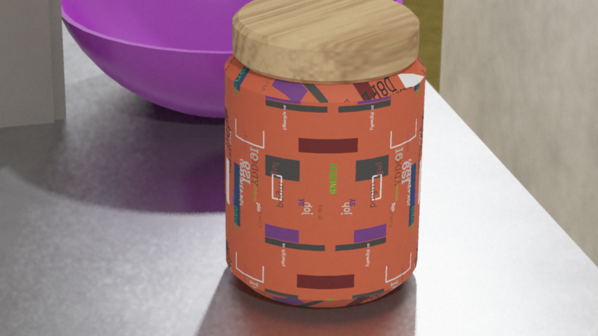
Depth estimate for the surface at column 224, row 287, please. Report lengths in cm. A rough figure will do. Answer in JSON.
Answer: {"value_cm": 64}
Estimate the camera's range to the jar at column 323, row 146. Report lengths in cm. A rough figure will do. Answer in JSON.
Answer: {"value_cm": 59}
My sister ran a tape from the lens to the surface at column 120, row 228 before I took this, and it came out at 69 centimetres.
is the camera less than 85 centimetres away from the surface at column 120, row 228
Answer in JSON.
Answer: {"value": true}
